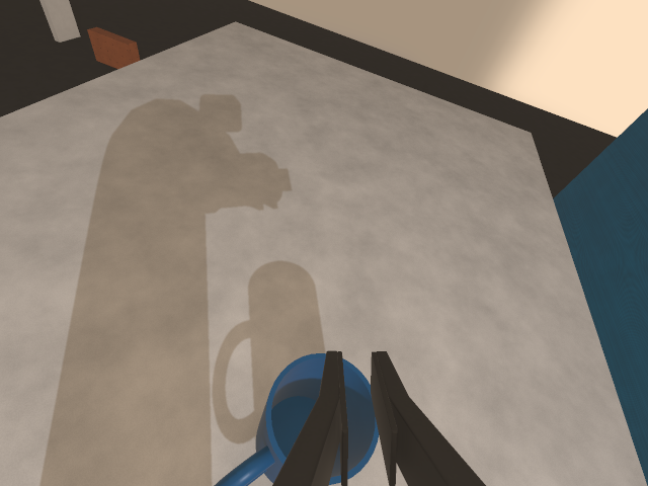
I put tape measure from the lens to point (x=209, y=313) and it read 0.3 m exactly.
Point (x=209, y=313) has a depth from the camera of 0.3 m.
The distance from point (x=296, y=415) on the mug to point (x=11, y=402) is 0.208 m.
